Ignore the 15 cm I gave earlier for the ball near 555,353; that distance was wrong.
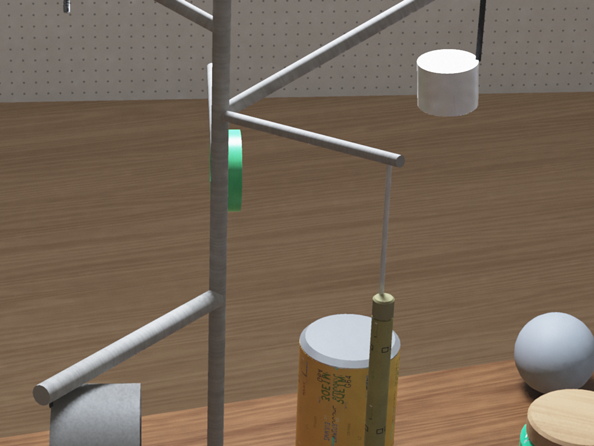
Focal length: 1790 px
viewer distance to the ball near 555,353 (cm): 141
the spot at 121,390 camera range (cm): 99
